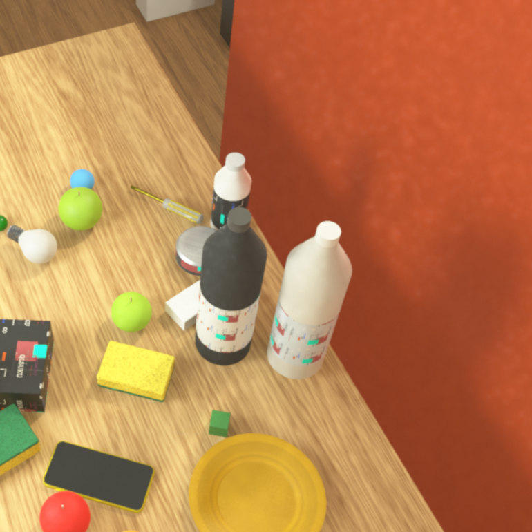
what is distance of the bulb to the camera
about 142 cm
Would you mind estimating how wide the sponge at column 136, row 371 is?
about 7 cm
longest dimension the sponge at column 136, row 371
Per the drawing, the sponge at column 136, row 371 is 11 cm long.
11 cm
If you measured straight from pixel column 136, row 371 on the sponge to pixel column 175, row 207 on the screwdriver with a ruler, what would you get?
about 35 cm
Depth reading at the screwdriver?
about 157 cm
